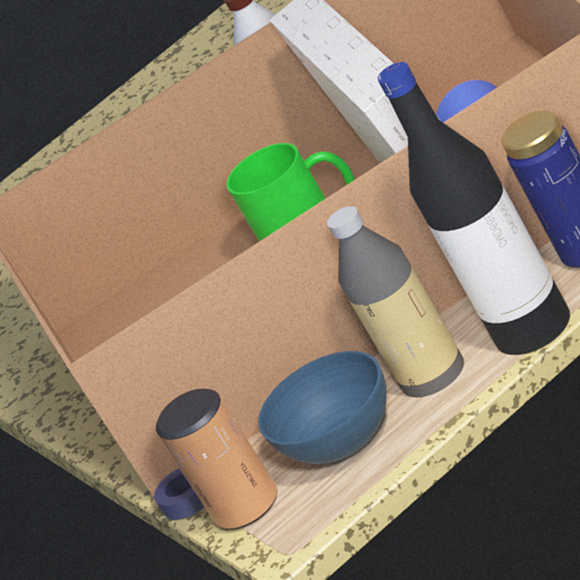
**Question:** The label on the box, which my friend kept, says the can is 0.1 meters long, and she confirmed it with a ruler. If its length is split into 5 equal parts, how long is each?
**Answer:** 0.02 meters

